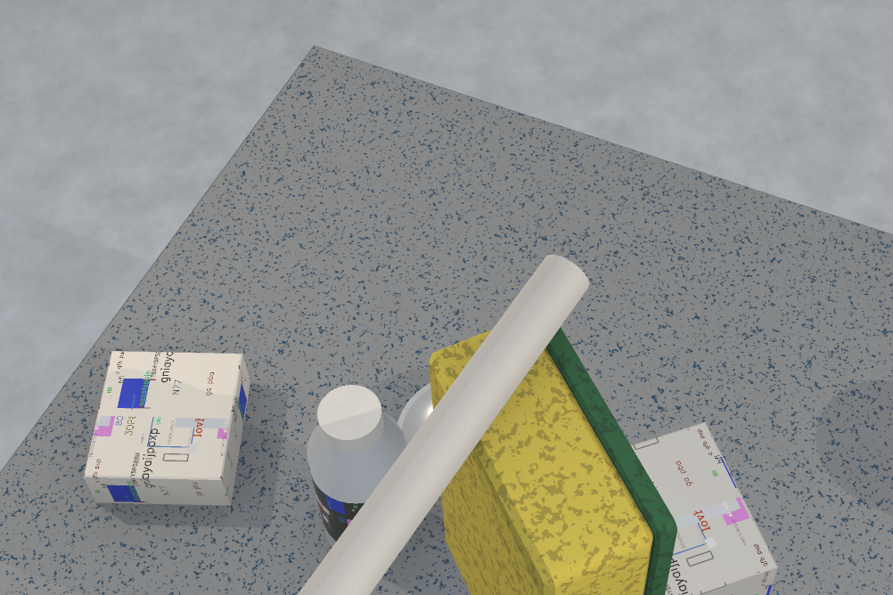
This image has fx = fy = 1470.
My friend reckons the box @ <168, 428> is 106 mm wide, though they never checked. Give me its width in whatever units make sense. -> It measures about 77 mm.
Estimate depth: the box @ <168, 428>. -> About 775 mm from the camera.
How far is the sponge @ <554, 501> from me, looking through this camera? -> Roughly 350 mm.
